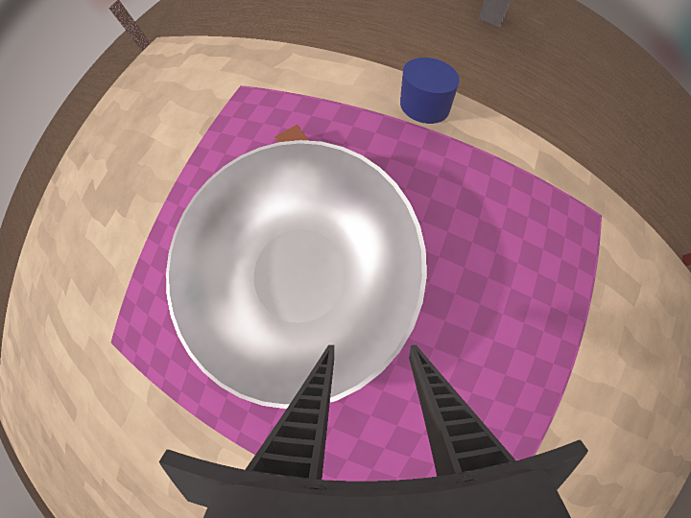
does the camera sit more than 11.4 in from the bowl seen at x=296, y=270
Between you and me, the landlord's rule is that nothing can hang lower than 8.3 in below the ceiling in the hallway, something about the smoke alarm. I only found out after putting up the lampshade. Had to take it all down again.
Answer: No
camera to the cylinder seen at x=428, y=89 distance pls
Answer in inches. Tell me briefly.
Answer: 8.4 in or so.
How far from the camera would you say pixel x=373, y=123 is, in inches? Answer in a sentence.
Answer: That's 10.2 in.
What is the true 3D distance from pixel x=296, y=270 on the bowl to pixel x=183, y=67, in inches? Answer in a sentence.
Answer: My estimate is 15.5 in.
